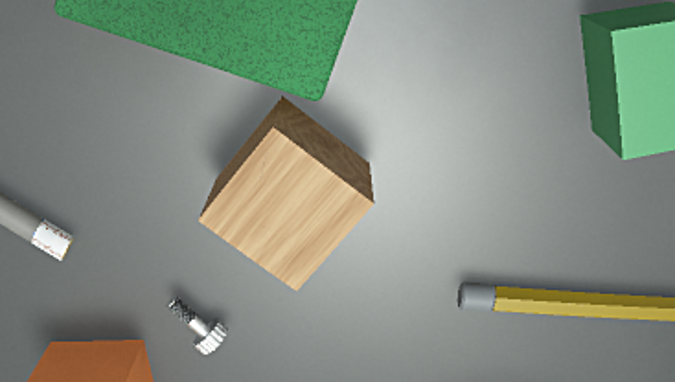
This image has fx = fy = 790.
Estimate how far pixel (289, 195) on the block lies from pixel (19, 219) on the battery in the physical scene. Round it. Looks like 11cm.
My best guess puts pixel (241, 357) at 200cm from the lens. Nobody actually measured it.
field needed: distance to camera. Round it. Around 31cm.
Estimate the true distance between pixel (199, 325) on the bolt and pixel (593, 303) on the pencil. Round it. Straight line: 15cm.
